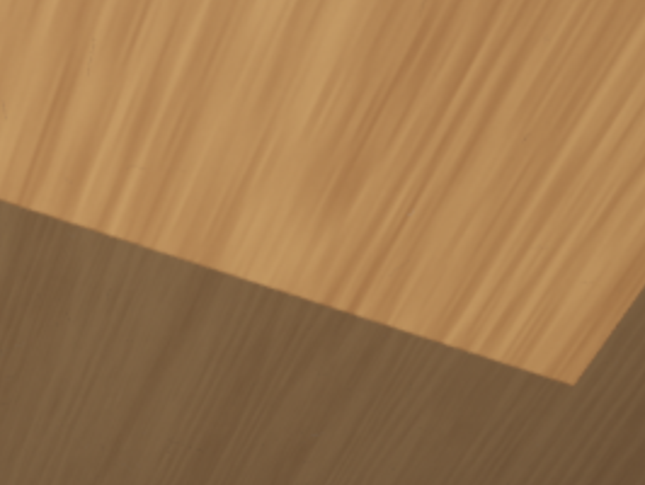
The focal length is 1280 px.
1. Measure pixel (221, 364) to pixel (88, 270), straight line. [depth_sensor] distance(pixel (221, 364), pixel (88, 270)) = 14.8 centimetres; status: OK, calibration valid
14.8 centimetres.
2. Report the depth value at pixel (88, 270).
104.5 centimetres.
